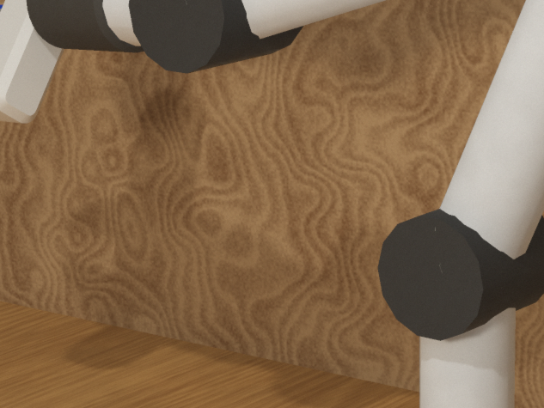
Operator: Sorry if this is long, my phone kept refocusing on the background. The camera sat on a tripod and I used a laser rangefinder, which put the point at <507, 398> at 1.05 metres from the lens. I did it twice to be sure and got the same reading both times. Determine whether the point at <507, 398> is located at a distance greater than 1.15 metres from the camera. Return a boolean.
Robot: false
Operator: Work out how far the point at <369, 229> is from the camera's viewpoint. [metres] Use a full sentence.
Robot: The depth at the point at <369, 229> is 1.29 metres.
